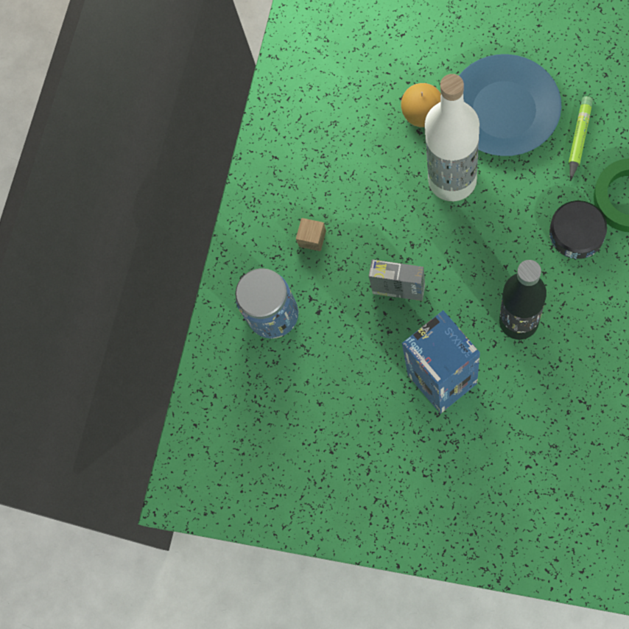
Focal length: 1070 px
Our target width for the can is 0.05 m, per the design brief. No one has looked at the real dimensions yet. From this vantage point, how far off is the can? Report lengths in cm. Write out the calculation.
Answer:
Actual size ≈ 8.4 cm
Opposite edges: (551, 220), (604, 238)
Size in pixels = √((604 − 551)² + (238 − 220)²) = 56 px
Depth = focal length × actual size ÷ size in pixels = 1070 × 8.4 ÷ 56 = 160.5 cm
